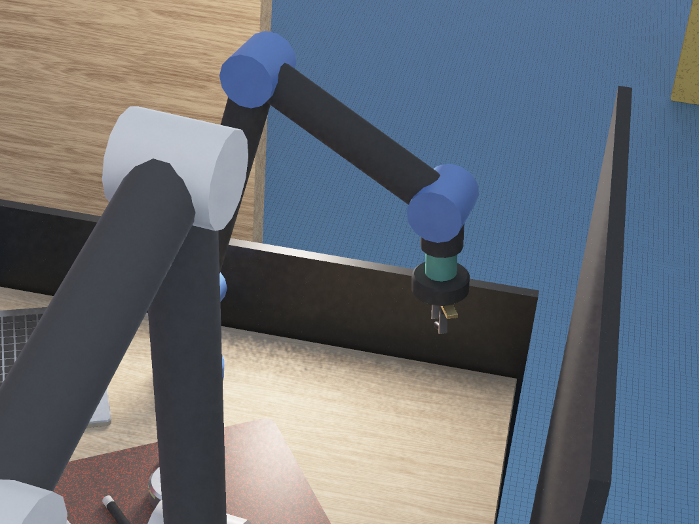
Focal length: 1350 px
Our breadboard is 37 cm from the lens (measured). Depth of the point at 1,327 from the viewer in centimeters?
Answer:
222.7 cm.
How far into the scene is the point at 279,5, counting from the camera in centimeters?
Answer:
535 cm.
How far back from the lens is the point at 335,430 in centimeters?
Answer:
209.3 cm.
